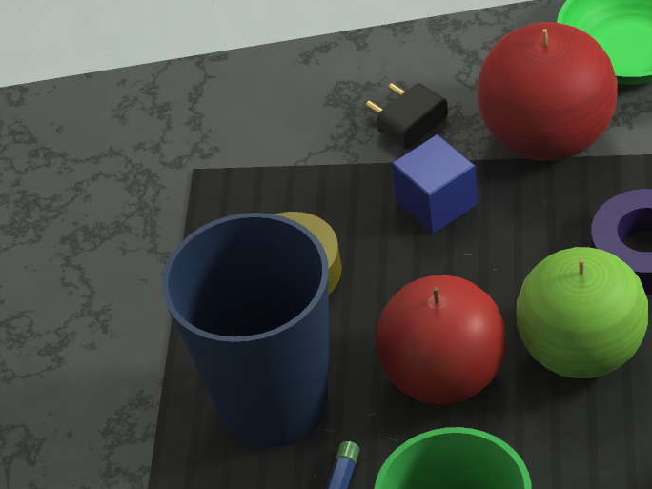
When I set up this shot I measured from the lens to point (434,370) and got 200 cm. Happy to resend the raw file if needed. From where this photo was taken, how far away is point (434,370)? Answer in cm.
200cm
